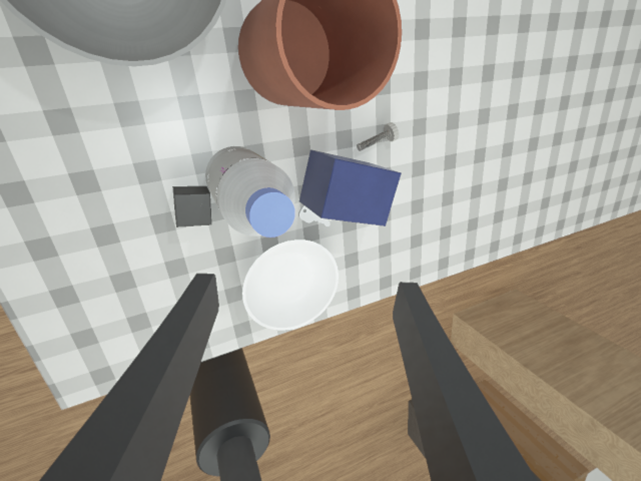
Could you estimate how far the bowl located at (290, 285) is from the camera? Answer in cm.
approx. 38.9cm
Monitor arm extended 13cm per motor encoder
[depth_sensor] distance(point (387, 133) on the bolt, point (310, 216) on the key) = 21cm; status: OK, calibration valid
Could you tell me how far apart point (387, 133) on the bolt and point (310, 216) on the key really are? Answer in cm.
21cm
